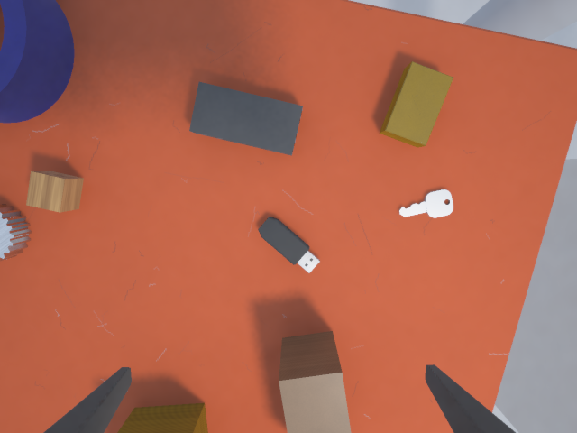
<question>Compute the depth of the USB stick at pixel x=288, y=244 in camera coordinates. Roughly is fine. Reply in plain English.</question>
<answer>27 cm, roughly.</answer>
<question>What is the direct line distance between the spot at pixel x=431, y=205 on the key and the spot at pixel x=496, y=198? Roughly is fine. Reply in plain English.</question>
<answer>I get 5 cm.</answer>
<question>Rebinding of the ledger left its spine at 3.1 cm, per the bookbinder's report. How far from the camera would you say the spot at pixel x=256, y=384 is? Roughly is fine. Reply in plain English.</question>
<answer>I'd say 29 cm.</answer>
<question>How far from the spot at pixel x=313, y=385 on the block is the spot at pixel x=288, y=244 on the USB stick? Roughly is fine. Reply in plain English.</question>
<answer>The distance is about 9 cm.</answer>
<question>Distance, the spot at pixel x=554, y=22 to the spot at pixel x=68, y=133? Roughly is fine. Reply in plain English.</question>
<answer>54 cm</answer>
